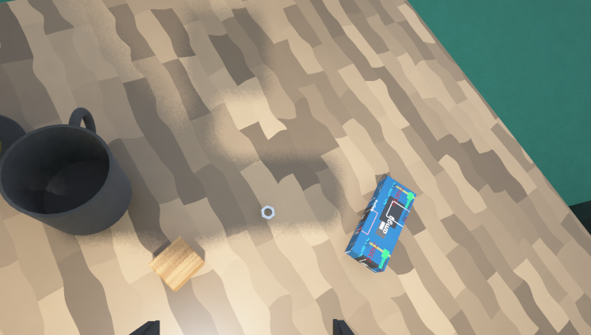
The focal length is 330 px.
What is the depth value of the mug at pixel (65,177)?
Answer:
~14.7 inches
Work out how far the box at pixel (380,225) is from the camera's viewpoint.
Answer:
~16.7 inches
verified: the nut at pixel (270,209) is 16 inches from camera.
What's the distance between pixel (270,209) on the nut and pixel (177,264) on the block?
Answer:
~4.9 inches
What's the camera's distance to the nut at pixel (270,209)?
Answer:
16 inches
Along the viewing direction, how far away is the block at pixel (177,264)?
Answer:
~12.9 inches
